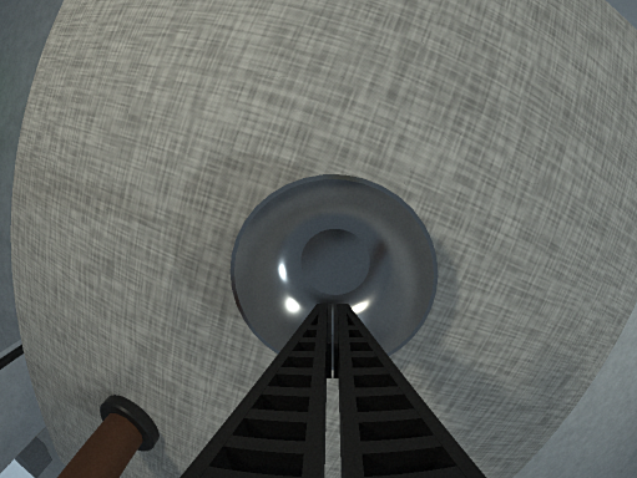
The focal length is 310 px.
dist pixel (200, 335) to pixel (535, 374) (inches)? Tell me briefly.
About 13.9 inches.
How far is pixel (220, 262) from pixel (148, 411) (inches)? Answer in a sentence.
That's roughly 9.6 inches.
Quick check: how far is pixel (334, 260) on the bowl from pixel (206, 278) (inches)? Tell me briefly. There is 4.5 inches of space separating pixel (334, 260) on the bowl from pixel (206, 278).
According to the information above, 4.5 inches.
